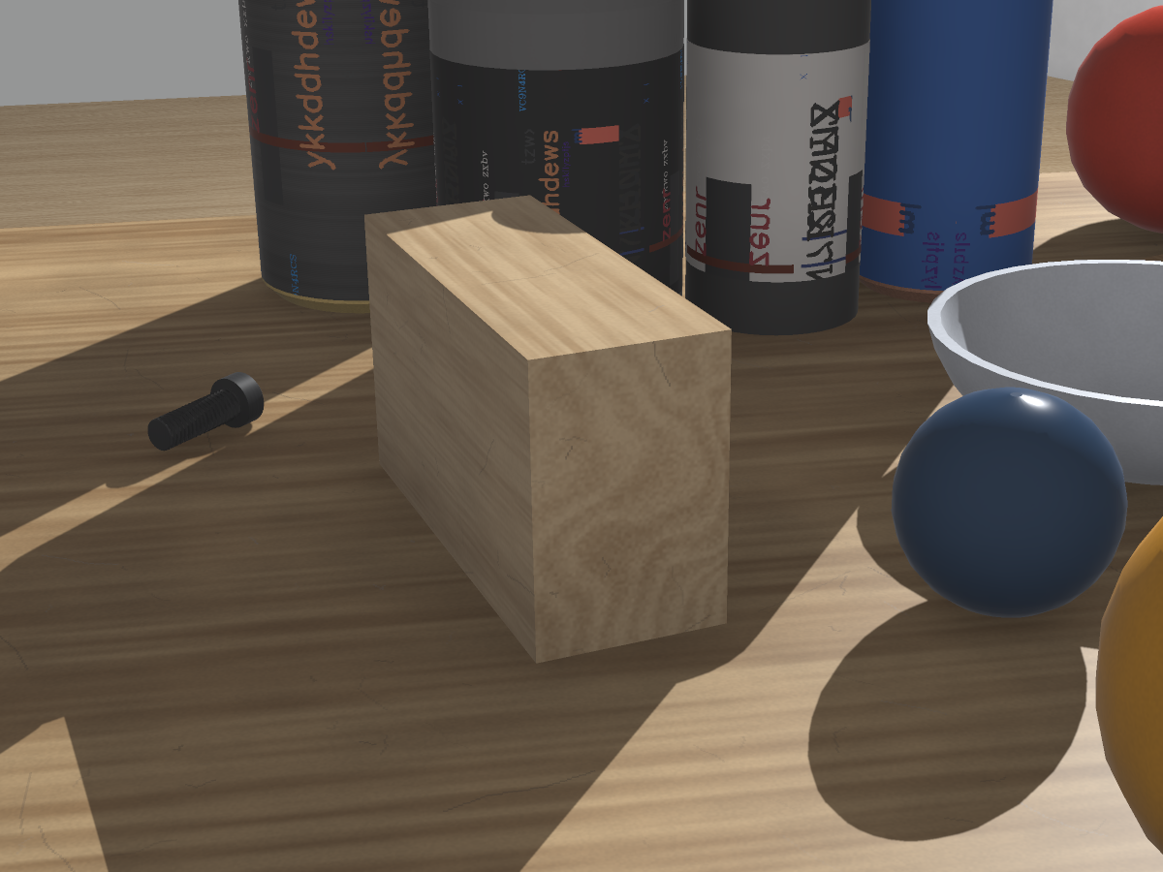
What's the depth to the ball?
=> 32.5 cm.
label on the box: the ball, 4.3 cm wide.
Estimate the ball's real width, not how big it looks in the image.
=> 4.3 cm.
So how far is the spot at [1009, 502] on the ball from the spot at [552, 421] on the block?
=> 8.4 cm.
